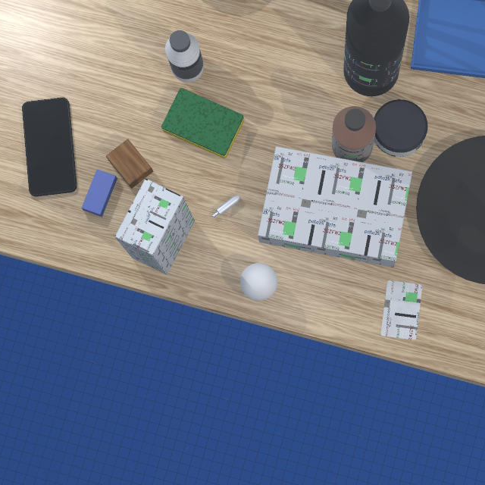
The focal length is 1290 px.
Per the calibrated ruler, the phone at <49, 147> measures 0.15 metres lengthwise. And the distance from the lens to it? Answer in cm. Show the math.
Real size = 15.0 cm (as stated)
Edge pixels: (44, 99), (53, 194)
Size in pixels = √((53 - 44)² + (194 - 99)²) = 95 px
Depth = focal length · real size / size in pixels = 1290 · 15.0 / 95 = 203.7 cm
